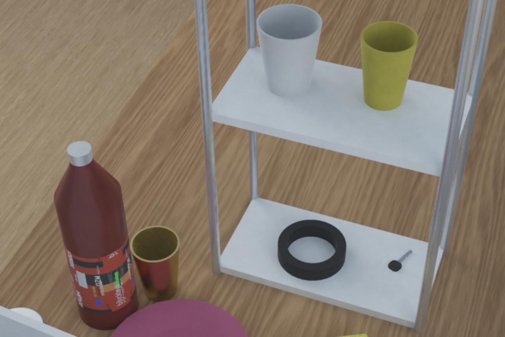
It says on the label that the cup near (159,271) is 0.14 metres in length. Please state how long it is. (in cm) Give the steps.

Actual span = 14.0 cm (as stated)
There's nothing to calculate: the length is 14.0 cm.
